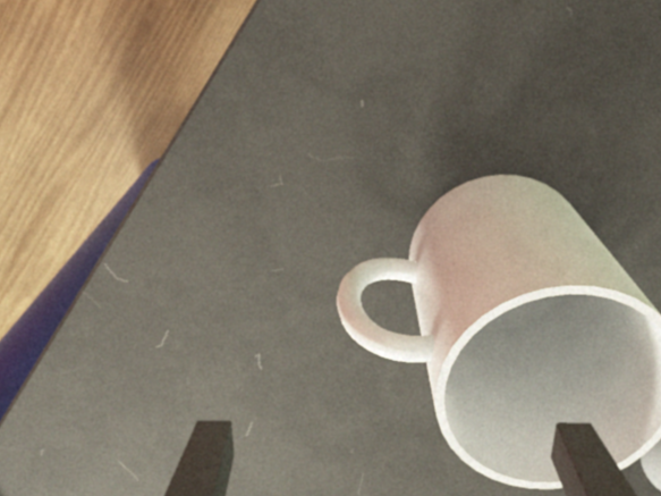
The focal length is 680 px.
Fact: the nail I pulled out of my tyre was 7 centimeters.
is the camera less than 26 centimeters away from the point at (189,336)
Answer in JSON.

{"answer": false}

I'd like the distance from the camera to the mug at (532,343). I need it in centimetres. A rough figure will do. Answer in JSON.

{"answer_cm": 34}

